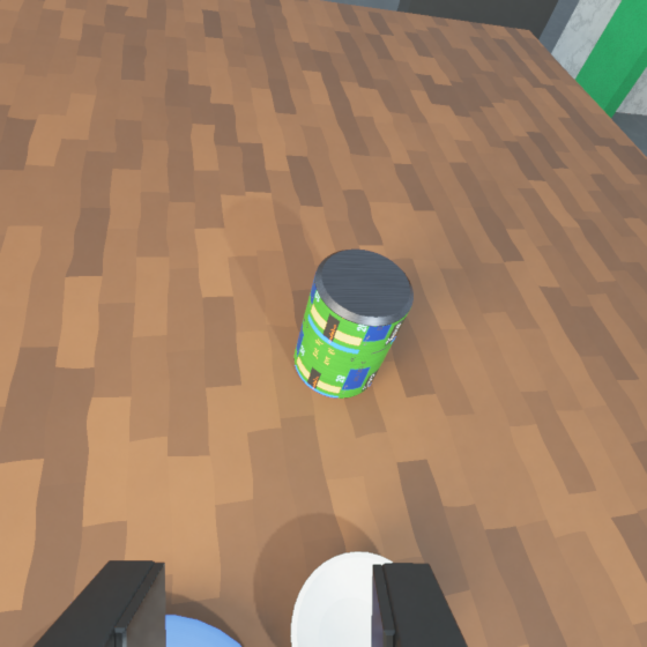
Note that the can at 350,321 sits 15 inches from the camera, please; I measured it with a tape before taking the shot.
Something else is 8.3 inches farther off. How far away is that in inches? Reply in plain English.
Going by the figure you gave, it's 23.3 inches.
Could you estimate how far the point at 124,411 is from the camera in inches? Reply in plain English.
16.8 inches from the camera.
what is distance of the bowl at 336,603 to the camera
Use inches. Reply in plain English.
It's 14.3 inches away.
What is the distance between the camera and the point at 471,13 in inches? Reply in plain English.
The camera is 76.5 inches from the point at 471,13.
